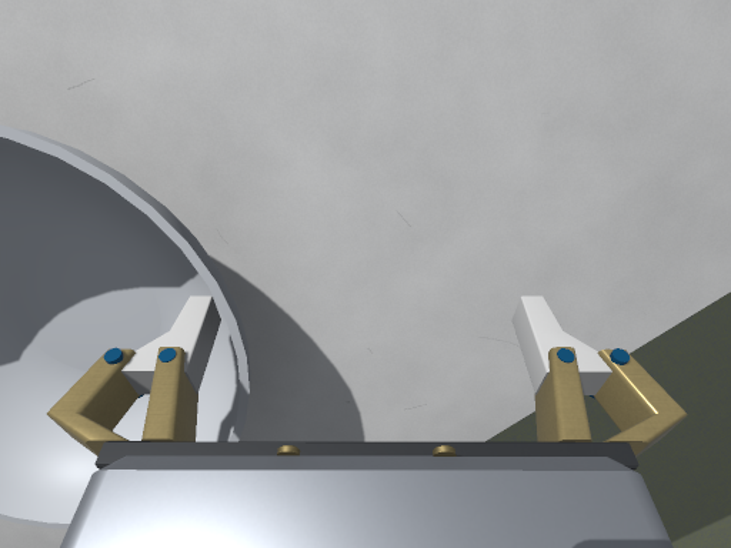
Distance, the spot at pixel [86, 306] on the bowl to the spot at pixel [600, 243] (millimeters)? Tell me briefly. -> It comes to 204 mm.
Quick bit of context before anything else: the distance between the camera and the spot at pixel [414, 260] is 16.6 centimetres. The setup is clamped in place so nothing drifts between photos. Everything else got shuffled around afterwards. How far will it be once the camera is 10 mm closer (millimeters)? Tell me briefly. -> That would be 156 mm.
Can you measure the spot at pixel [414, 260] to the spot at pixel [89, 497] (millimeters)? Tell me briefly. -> It comes to 121 mm.
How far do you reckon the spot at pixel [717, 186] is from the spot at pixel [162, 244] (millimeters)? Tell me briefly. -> It comes to 203 mm.
